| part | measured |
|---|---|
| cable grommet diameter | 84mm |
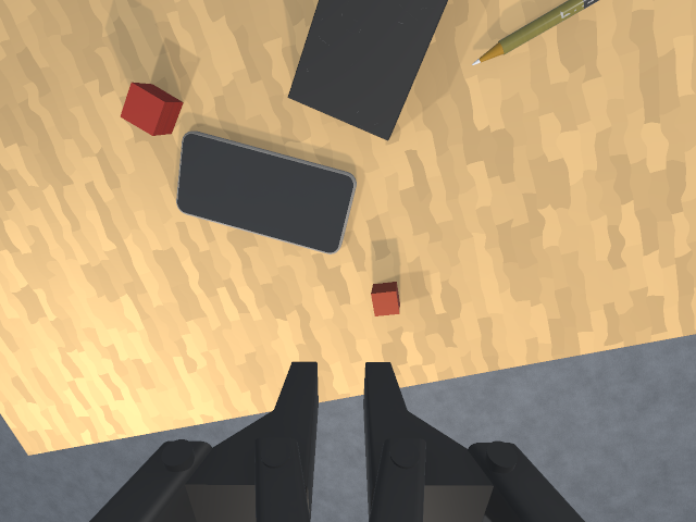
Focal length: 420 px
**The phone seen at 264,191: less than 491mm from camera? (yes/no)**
Yes.

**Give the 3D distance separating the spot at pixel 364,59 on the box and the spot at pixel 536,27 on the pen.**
126mm.

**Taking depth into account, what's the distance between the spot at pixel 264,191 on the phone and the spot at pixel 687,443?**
1510mm.

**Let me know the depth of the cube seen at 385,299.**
380mm.

